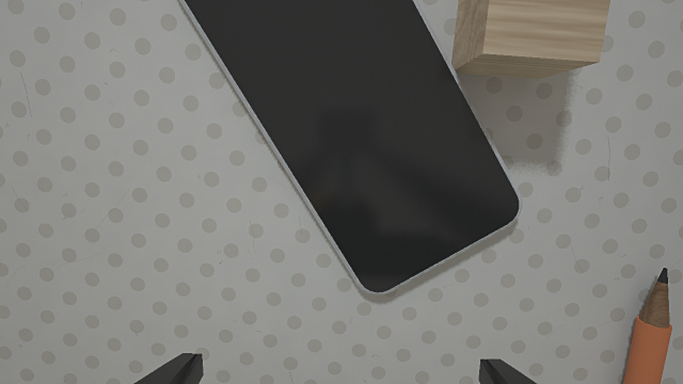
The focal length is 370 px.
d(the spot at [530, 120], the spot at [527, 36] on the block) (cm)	4.8
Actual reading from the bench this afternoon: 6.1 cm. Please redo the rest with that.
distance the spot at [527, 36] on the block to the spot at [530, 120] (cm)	6.1
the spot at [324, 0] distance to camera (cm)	17.6
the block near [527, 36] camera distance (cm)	14.4
